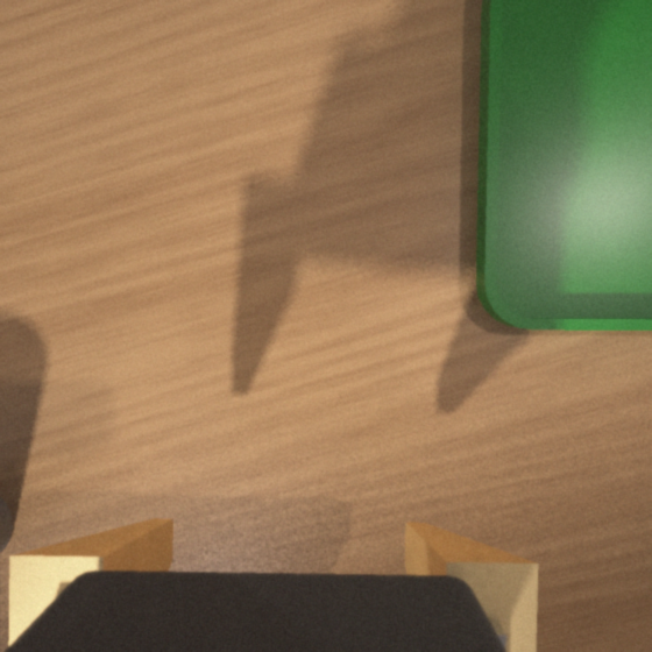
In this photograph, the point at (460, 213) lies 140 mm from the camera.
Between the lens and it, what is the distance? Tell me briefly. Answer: The point at (460, 213) sits 140 mm from the camera.
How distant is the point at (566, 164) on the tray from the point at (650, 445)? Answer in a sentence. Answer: The vector from the point at (566, 164) on the tray to the point at (650, 445) has a length of 93 mm.
